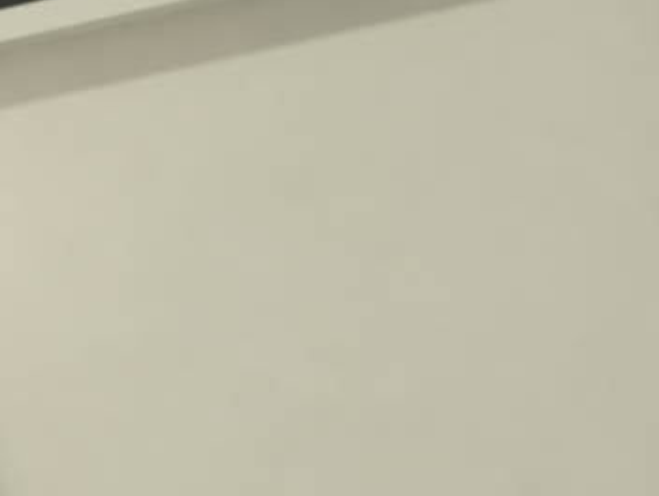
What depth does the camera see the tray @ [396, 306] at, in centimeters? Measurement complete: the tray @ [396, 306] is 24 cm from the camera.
The camera is 24 cm from the tray @ [396, 306].

